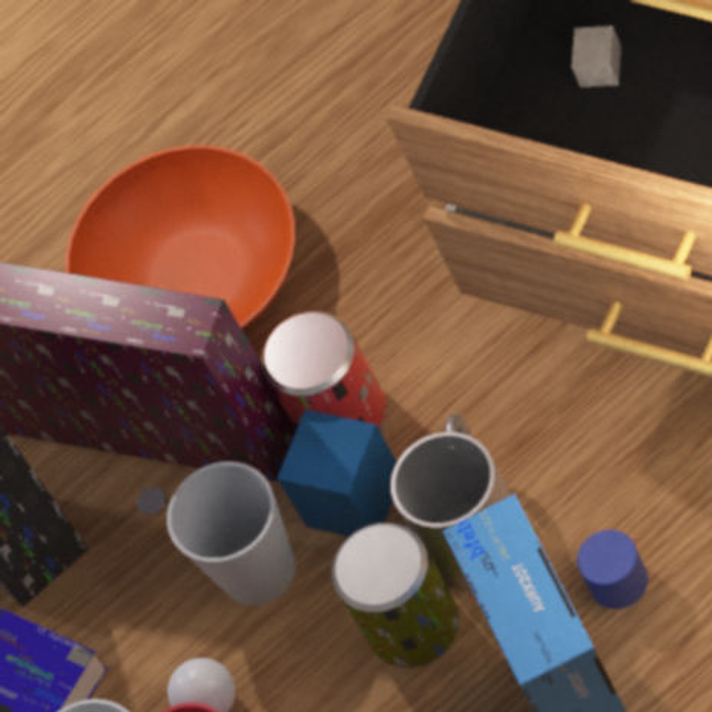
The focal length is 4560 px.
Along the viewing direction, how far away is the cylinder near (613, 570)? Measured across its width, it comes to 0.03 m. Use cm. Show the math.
Actual size = 3.0 cm (as stated)
Edge pixels: (587, 582), (639, 556)
Size in pixels = sqrt((639 - 587)^2 + (582 - 556)^2) = 58 px
Depth = focal length * actual size / size in pixels = 4560 * 3.0 / 58 = 235.9 cm
